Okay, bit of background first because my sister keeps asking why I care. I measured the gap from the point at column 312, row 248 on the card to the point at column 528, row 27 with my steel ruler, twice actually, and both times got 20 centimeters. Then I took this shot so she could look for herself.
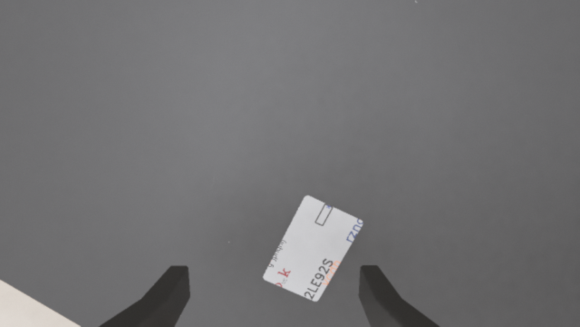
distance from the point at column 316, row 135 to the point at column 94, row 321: 23.1 centimeters
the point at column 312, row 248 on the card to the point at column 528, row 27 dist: 20 centimeters
